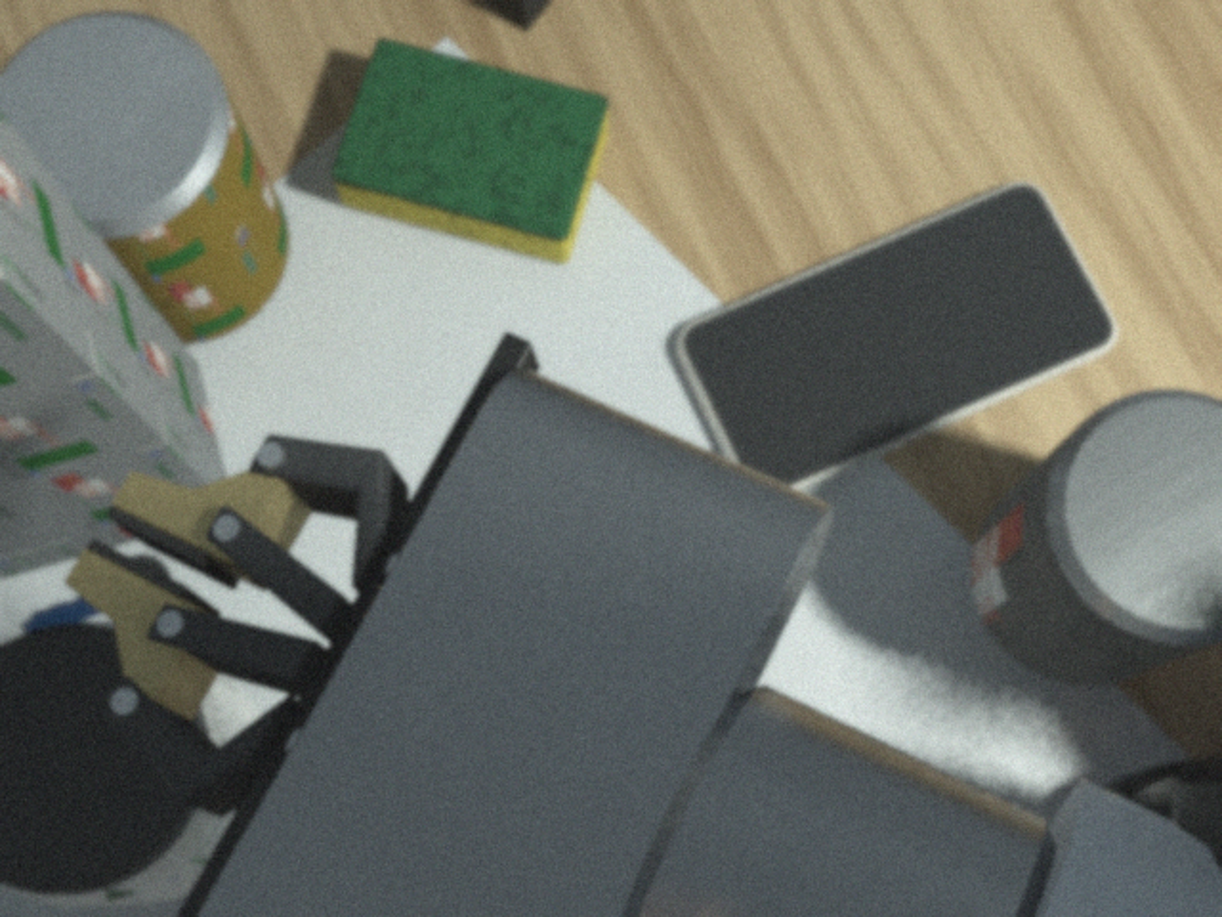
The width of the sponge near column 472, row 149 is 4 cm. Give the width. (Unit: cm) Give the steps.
Actual size: about 4.0 cm (as stated)
No estimate is needed, so the answer is 4.0 cm.
